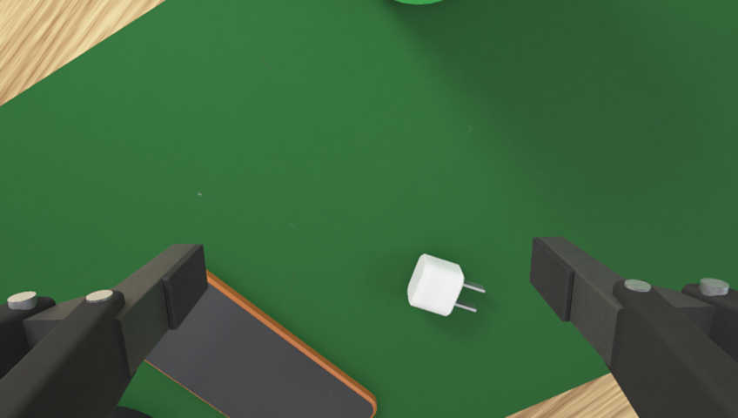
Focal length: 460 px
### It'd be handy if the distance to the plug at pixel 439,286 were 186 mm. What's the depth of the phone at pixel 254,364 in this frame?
approximately 280 mm

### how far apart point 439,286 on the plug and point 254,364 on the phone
approximately 124 mm

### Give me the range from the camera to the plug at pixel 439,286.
approximately 248 mm

